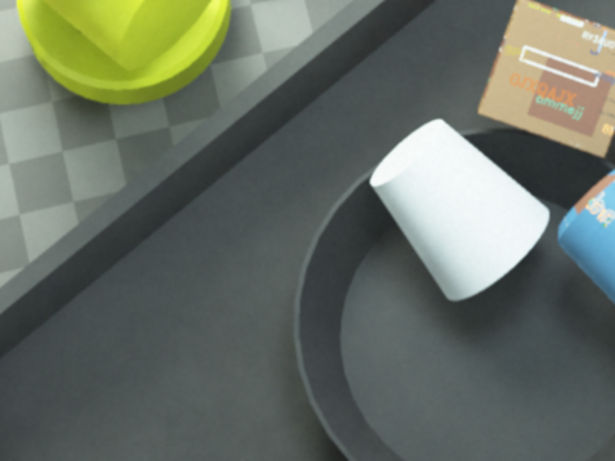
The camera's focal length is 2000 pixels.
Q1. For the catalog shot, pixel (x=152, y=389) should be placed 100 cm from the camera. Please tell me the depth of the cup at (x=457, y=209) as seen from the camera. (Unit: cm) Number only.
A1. 114.4

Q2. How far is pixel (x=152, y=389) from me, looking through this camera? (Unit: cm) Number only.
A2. 121

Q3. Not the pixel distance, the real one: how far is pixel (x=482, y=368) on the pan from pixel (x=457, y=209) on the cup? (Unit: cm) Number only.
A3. 11.4

